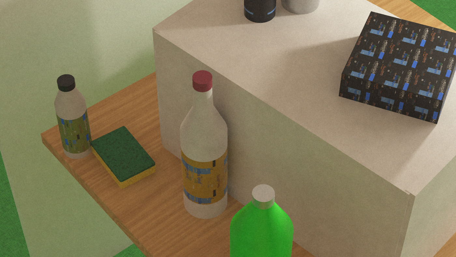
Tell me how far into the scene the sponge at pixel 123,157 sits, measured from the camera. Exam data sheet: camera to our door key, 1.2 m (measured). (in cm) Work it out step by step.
Physical span: about 7.6 cm
Endpoints: (106, 169), (139, 144)
Apparent span = sqrt((139 - 106)^2 + (169 - 144)^2) = 41 px
Focal length: about 890 px
Distance = focal length * physical span / apparent span = 890 * 7.6 / 41 = 165.0 cm
